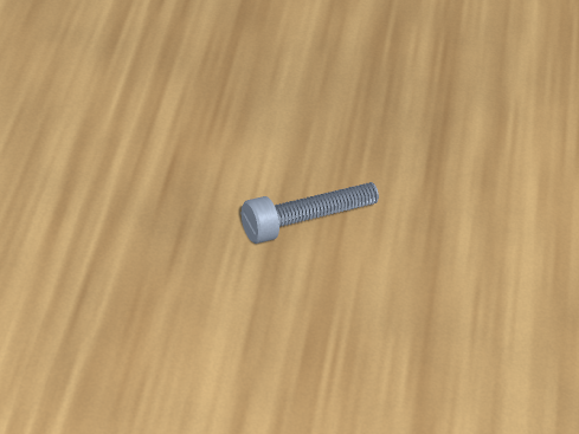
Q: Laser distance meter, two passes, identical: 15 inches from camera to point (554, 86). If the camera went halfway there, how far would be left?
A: 7.5 inches.
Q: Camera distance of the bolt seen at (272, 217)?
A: 12.8 inches.
